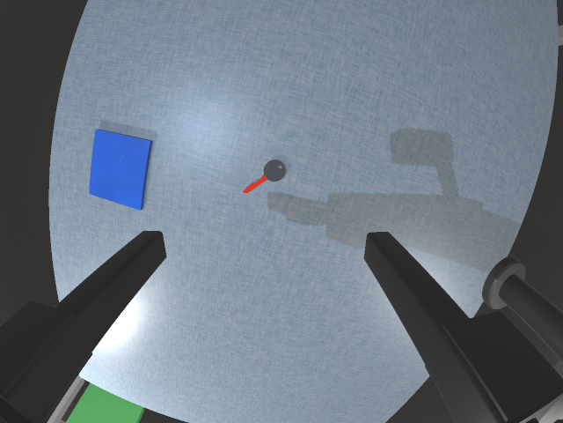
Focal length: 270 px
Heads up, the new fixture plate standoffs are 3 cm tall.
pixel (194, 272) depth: 31 cm
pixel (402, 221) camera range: 29 cm
